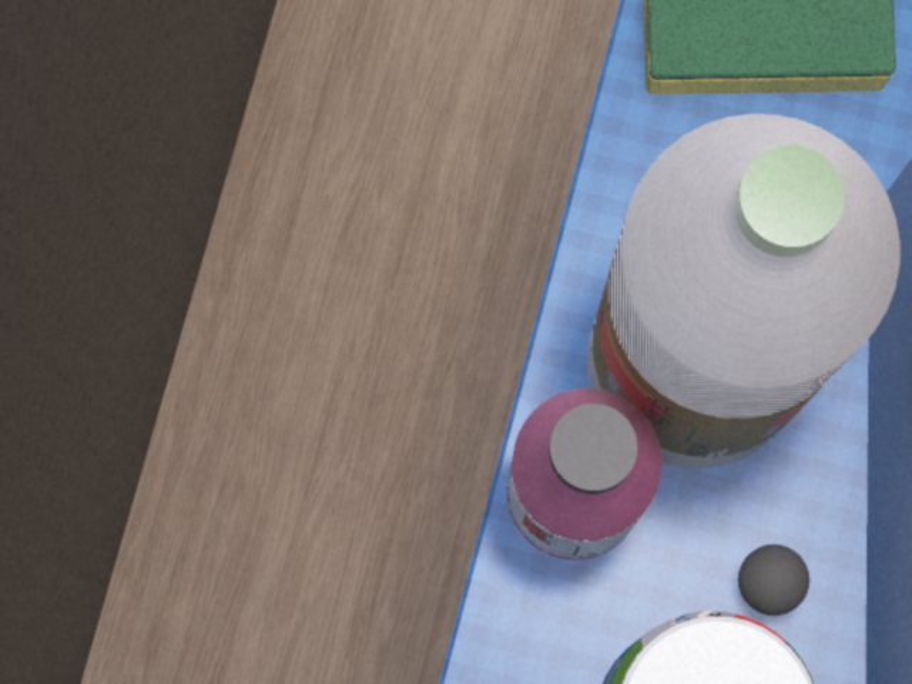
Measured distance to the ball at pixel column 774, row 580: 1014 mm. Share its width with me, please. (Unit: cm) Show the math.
Distance = 101.4 cm, as given
Edge pixels: (738, 579), (808, 579)
Span in pixels = 808 - 738 = 70 px
Focal length ~ 2590 px
Real span = distance * span in pixels / focal length = 101.4 * 70 / 2590 = 2.7 cm
